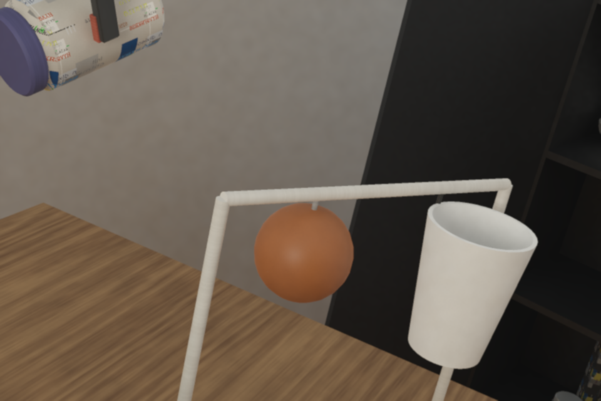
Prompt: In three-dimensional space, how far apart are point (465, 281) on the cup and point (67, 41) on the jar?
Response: 12.9 in

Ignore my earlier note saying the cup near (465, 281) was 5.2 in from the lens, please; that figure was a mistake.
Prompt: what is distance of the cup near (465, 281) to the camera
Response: 24.4 in

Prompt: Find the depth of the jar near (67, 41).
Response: 26.1 in

